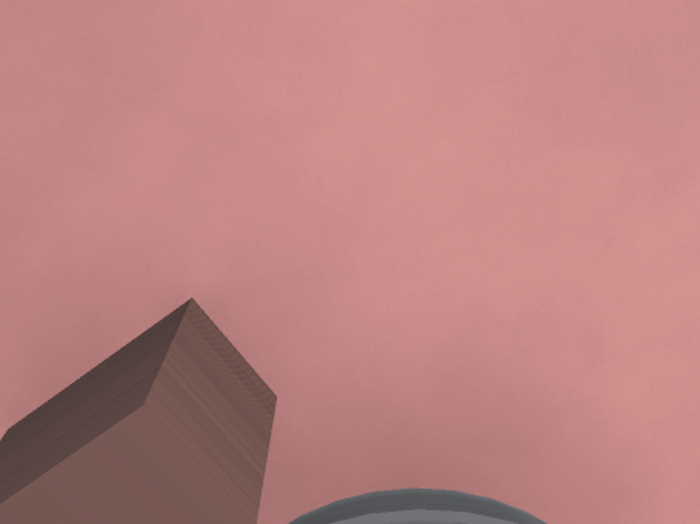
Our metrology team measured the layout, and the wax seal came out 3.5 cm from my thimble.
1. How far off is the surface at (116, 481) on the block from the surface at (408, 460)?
9.2 cm.
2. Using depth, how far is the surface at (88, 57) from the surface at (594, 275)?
14.1 cm.
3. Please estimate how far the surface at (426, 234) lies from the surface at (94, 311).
9.2 cm.
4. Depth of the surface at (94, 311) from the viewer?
22.9 cm.
